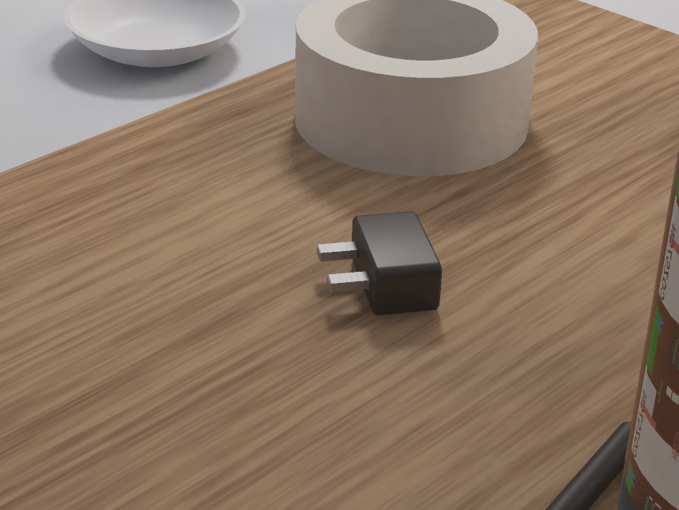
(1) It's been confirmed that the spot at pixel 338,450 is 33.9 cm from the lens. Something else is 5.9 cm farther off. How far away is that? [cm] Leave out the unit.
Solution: 39.8
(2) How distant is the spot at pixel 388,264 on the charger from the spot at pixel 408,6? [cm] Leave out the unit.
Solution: 14.9
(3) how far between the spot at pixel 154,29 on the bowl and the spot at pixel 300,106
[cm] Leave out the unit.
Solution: 10.3
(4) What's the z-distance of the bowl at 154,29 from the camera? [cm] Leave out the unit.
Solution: 55
